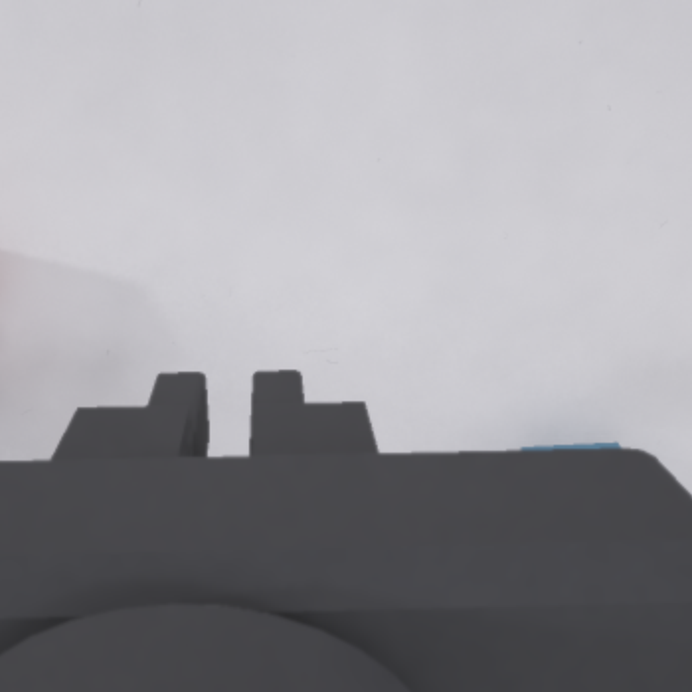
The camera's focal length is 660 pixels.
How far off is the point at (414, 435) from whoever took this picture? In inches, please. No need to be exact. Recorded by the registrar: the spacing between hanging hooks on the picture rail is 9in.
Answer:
around 10in
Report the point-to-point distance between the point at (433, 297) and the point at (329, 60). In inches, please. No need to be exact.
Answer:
around 3in
